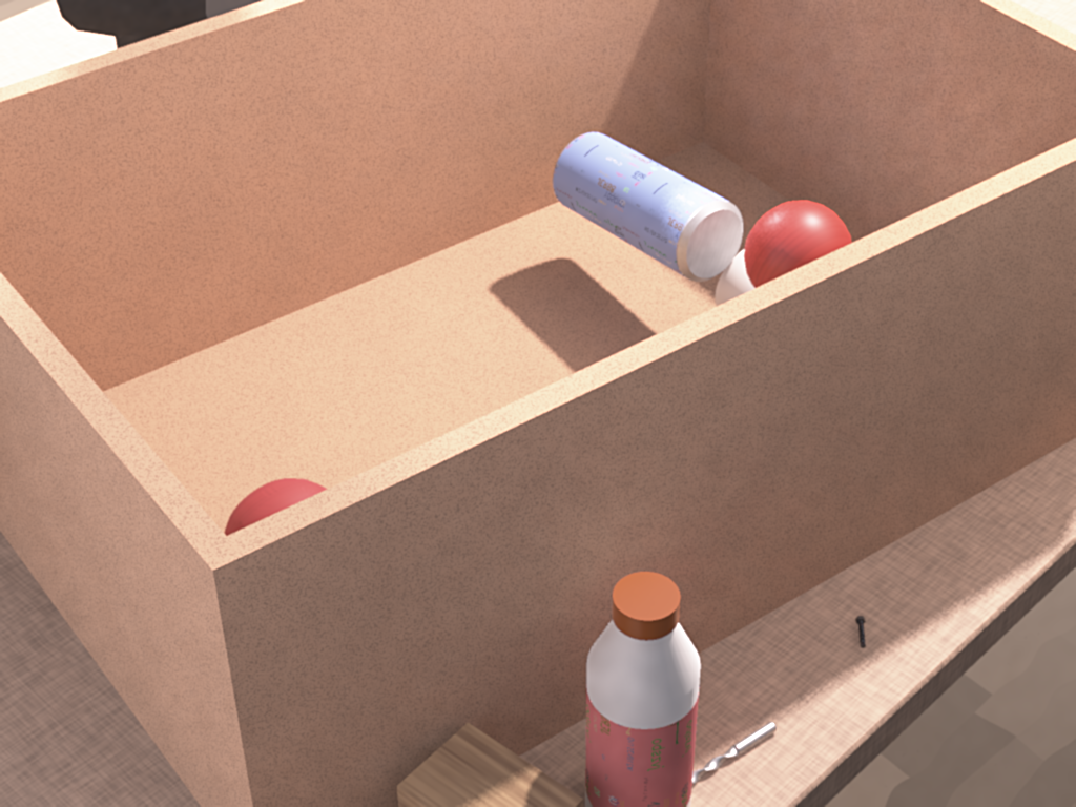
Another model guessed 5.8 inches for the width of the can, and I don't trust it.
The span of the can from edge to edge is 2 inches.
